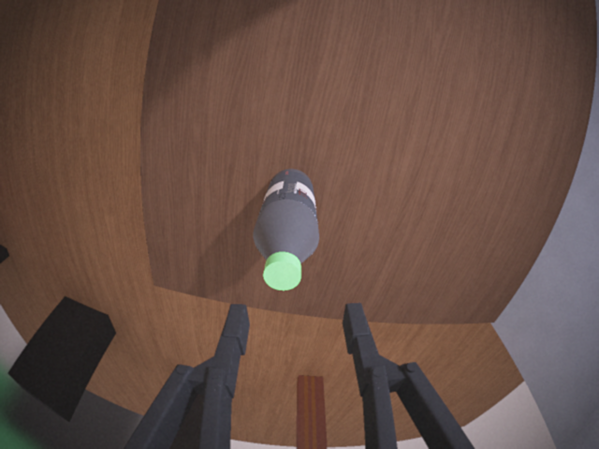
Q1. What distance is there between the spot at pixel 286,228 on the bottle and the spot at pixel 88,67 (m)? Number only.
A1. 1.409

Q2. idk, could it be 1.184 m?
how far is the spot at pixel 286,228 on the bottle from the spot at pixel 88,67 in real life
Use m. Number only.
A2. 1.409

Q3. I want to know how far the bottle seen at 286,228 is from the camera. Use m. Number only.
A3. 0.225

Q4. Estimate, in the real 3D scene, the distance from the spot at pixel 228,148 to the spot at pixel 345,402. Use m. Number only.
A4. 2.648

